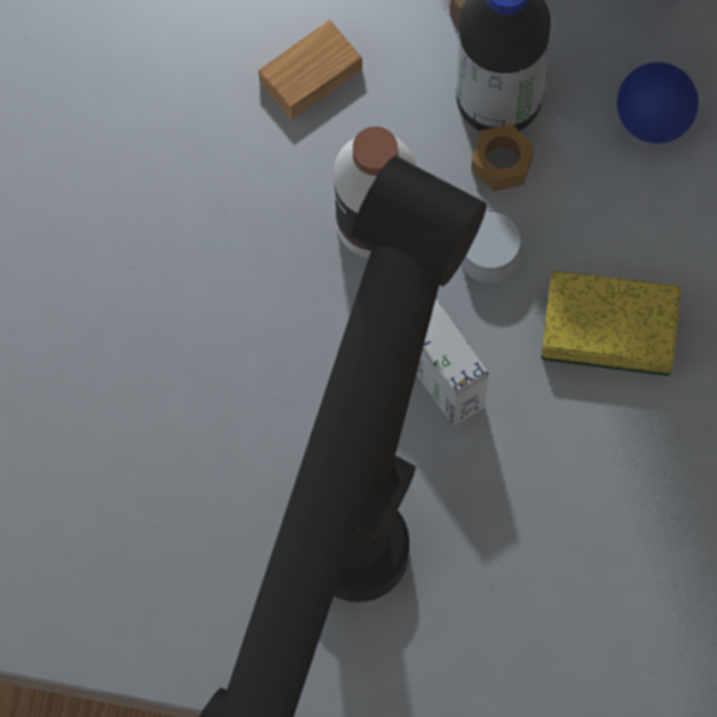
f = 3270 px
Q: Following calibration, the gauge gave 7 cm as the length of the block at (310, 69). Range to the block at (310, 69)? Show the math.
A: Real size = 7.0 cm (from the question)
Edges: (273, 96), (348, 42)
Apparent size = √((348 - 273)² + (96 - 42)²) = 92 px
Distance = focal length × real size / apparent size = 3270 × 7.0 / 92 = 248.8 cm
